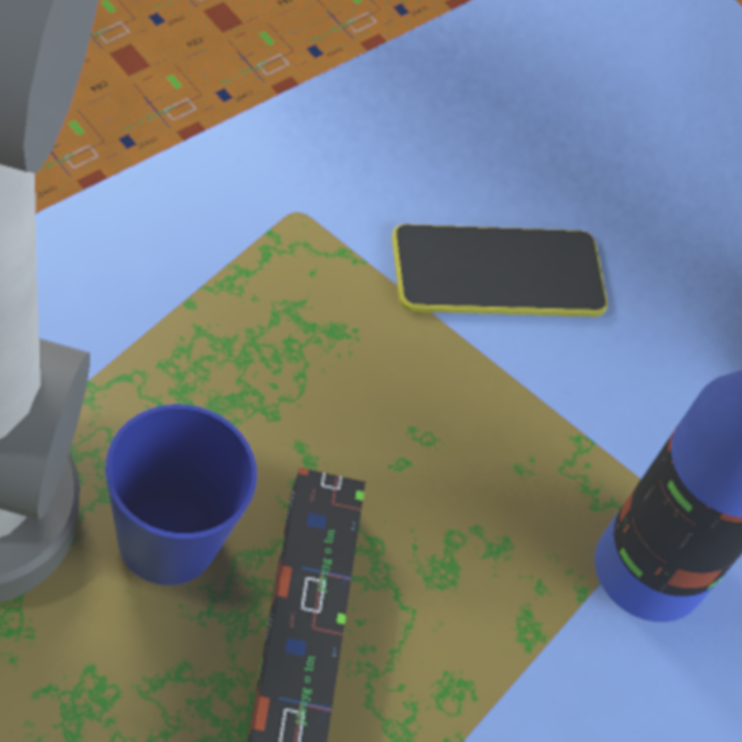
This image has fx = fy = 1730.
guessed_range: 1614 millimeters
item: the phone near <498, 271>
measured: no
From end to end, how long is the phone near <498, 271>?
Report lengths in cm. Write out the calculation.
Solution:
Distance ≈ 124.5 cm
Edge pixels: (397, 267), (602, 273)
Size in pixels = √((602 - 397)² + (273 - 267)²) = 205 px
Physical size = distance × size in pixels / focal length = 124.5 × 205 / 1730 = 14.8 cm
